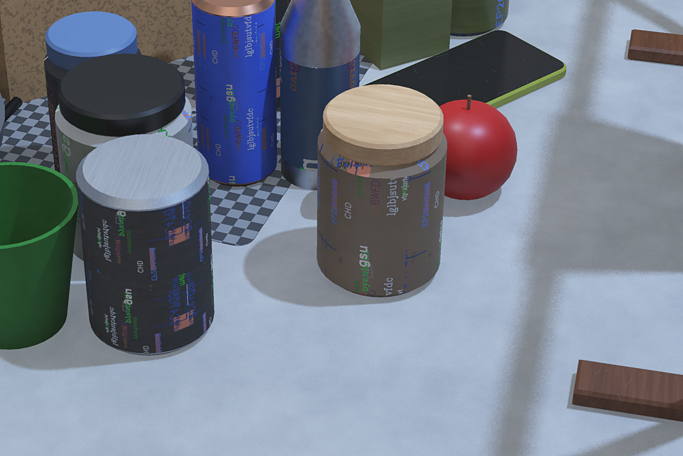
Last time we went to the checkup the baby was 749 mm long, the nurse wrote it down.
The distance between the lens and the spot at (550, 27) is 1292 mm.
